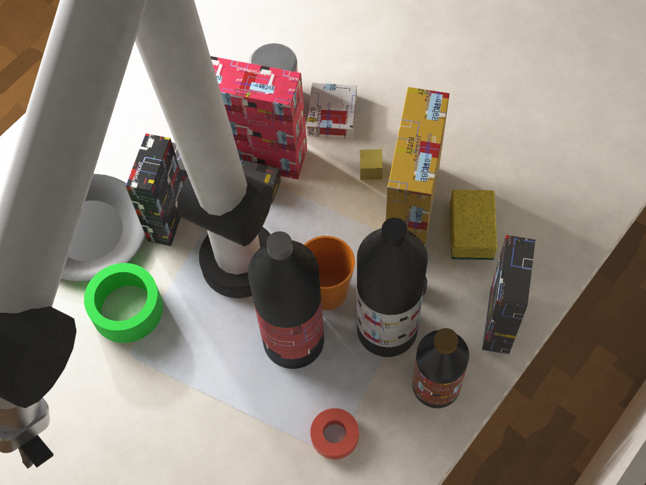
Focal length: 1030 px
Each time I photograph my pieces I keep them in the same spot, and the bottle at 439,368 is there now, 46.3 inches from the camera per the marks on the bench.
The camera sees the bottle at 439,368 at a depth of 46.3 inches.
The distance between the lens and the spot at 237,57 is 60.3 inches.
